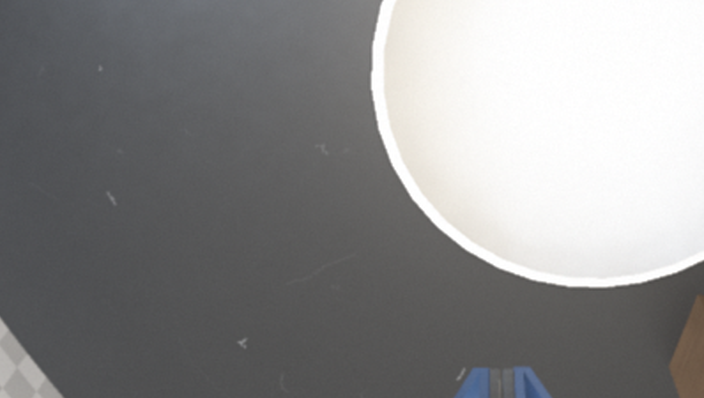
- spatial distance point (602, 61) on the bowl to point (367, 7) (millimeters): 87
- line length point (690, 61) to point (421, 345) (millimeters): 169
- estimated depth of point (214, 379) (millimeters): 336
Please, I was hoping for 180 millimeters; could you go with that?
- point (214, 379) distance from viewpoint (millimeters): 336
